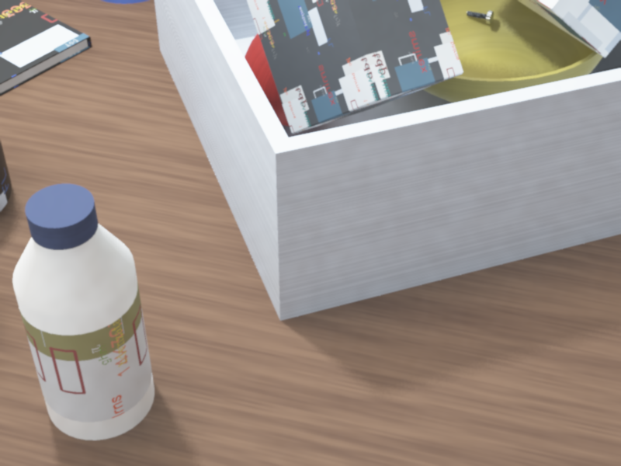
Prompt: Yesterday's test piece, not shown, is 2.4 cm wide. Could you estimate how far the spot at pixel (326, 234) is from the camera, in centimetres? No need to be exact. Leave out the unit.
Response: 55

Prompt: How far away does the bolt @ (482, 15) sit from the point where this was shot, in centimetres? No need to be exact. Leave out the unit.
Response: 77

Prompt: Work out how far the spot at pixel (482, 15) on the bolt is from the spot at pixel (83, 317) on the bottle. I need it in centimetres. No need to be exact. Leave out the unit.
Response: 43

